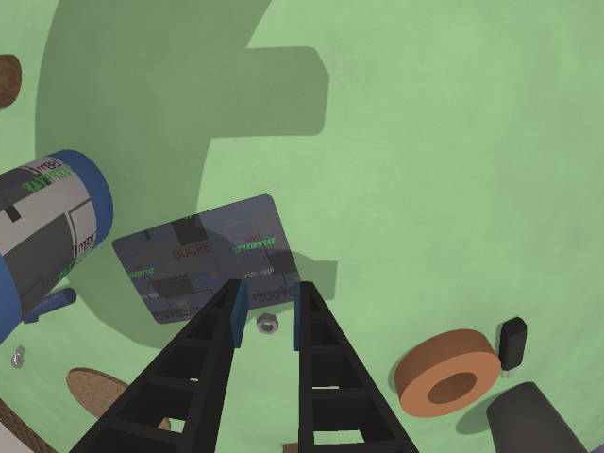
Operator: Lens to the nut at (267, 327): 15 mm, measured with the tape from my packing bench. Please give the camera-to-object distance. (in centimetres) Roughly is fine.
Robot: That 15 mm doesn't fit this picture. I'd estimate 15 centimeters.
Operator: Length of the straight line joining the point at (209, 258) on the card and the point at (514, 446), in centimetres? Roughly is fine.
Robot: 24 centimeters.
